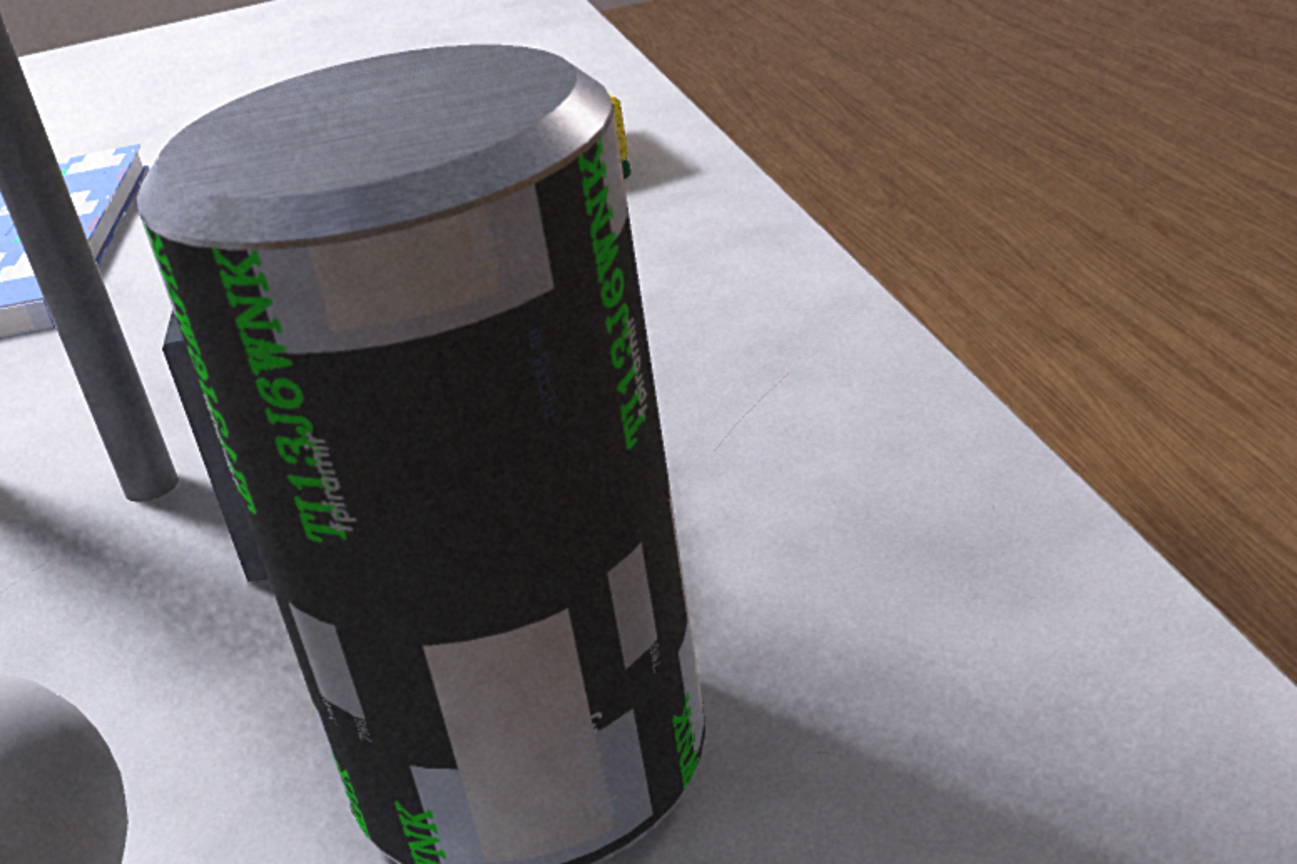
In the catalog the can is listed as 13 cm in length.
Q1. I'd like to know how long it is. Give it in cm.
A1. 13 cm

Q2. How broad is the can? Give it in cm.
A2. Around 6.2 cm

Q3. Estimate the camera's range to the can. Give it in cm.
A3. Around 17.5 cm

